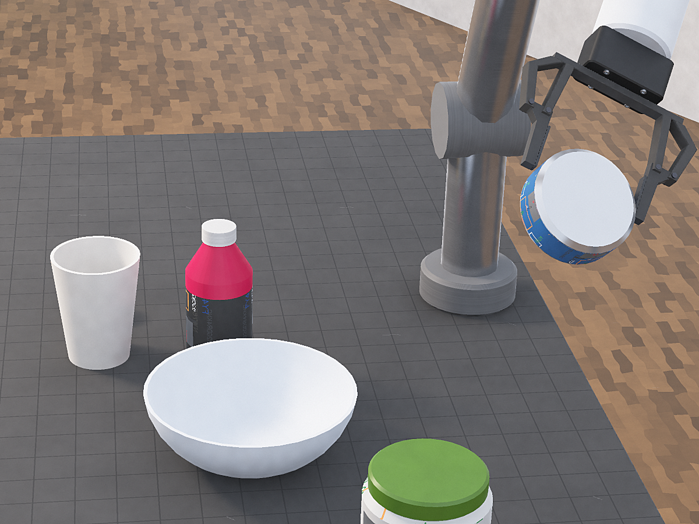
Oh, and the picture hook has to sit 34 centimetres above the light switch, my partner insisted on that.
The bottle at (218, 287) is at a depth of 141.2 centimetres.
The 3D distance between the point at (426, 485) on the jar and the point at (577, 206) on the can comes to 26.3 centimetres.
